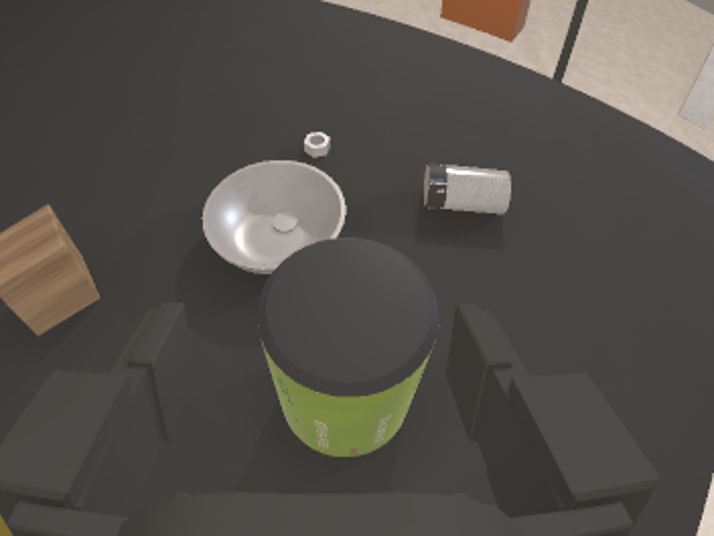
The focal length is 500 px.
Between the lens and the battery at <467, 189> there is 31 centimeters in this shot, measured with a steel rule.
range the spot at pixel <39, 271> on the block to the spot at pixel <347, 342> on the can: 19 centimeters.
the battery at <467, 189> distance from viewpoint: 31 centimeters.
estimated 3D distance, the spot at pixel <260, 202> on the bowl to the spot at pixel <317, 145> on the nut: 6 centimeters.
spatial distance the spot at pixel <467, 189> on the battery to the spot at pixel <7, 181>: 37 centimeters.
